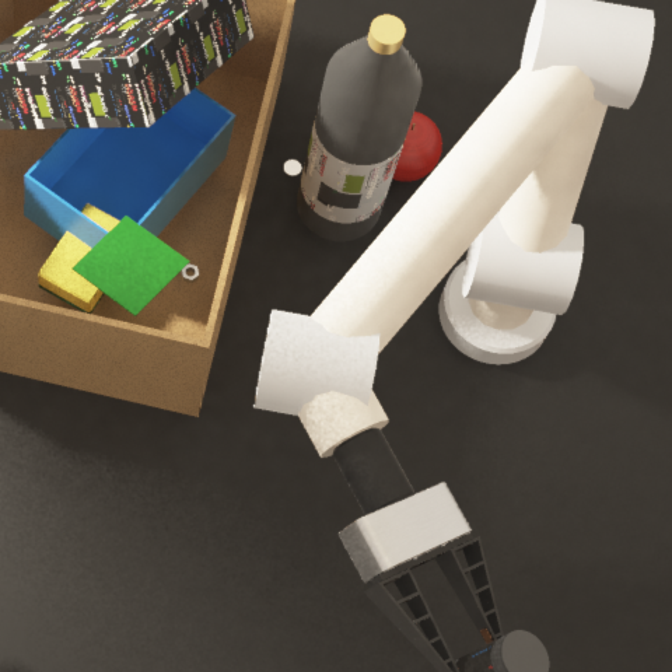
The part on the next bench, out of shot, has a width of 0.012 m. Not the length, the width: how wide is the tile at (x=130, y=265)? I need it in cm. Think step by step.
Depth ≈ 156.1 cm
Edges: (103, 238), (157, 291)
Size in pixels = √((157 − 103)² + (291 − 238)²) = 76 px
Focal length ≈ 1650 px
Physical size = depth × size in pixels ÷ focal length = 156.1 × 76 ÷ 1650 = 7.2 cm
